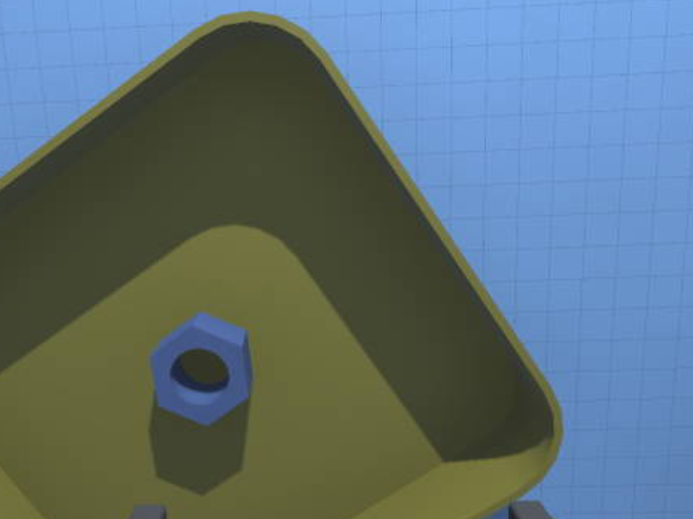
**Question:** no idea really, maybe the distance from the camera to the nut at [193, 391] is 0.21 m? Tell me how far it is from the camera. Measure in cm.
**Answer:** 24.3 centimetres

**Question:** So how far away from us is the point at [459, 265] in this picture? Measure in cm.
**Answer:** 20.9 centimetres

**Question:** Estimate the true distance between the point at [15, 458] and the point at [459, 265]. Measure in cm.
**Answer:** 22.1 centimetres

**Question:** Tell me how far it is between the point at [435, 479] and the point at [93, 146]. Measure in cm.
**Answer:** 20.9 centimetres

